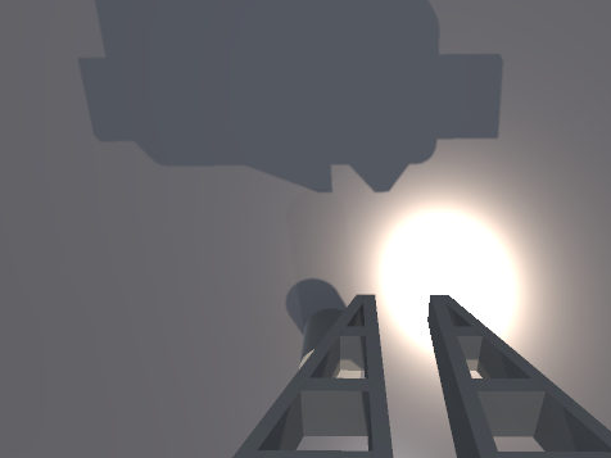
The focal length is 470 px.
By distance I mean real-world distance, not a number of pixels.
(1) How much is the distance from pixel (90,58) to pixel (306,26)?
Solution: 6.8 centimeters
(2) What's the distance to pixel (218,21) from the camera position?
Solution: 14.1 centimeters
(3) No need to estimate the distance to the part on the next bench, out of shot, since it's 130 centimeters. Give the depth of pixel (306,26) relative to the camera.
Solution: 14 centimeters
